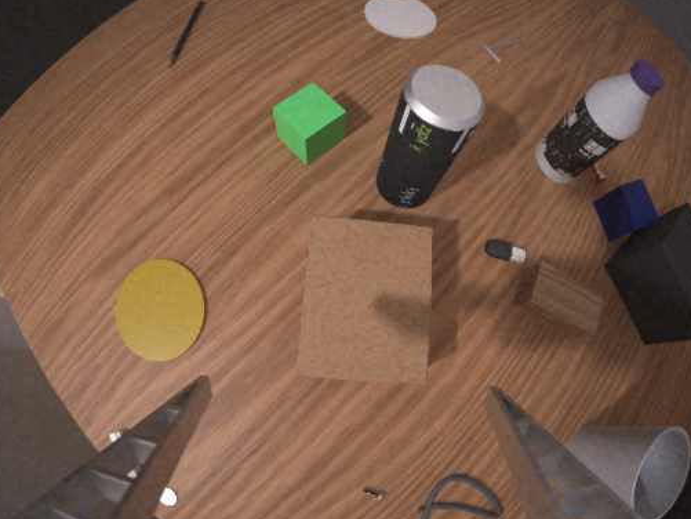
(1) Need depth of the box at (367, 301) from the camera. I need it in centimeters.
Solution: 24
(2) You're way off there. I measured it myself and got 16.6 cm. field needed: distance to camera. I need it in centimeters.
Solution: 16.6
